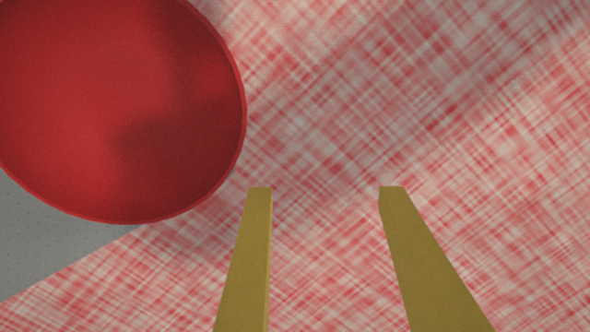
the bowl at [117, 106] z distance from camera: 337 mm.
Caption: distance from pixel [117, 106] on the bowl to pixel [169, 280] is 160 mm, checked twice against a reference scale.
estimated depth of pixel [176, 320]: 415 mm.
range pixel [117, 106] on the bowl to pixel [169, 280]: 160 mm.
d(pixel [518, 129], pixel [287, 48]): 188 mm.
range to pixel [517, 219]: 391 mm.
